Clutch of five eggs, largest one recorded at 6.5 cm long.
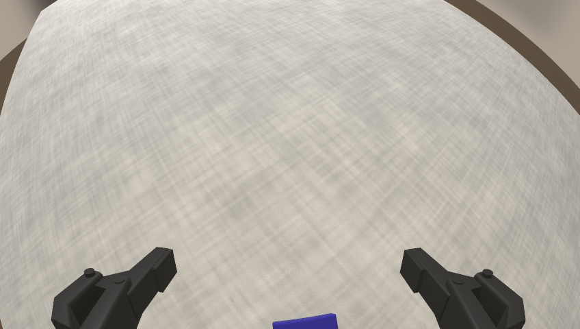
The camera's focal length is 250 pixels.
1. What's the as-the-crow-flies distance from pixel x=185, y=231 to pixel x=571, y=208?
45.3 cm.
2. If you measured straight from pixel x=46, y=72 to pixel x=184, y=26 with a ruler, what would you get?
28.8 cm.
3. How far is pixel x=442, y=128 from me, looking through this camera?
23 cm.
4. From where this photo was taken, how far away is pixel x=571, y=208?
18.1 cm.
